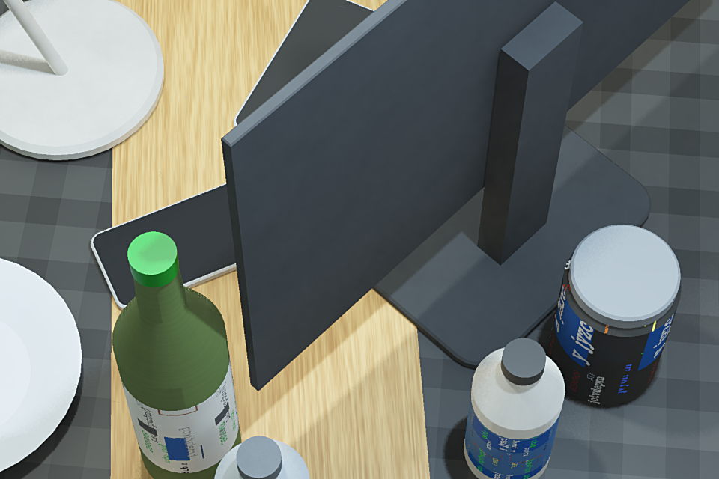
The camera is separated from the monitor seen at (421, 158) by 1.23 metres.
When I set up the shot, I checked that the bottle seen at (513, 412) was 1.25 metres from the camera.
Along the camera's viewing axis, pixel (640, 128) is 1.51 metres out.
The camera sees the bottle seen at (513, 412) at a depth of 1.25 metres.
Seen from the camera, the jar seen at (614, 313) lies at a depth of 1.27 metres.
